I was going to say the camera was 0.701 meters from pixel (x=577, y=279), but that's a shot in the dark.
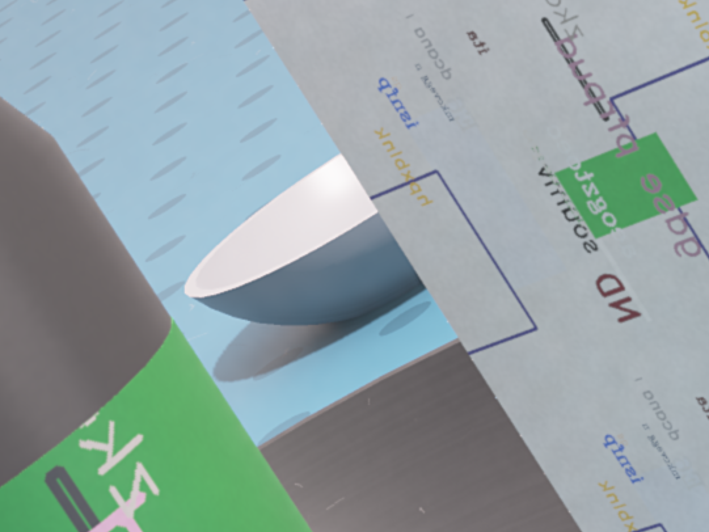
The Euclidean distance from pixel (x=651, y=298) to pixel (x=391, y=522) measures 0.189 meters.
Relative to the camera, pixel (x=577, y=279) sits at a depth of 0.522 meters.
